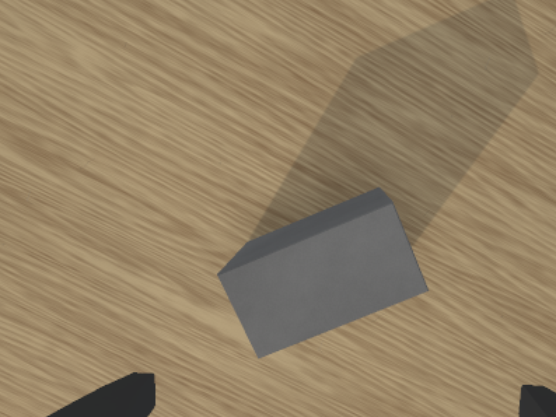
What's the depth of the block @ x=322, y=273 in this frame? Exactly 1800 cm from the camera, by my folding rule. About 20.3 cm, going by the photo. Is 1800 cm a typo?
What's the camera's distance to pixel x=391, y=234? I'd say 19.4 cm.
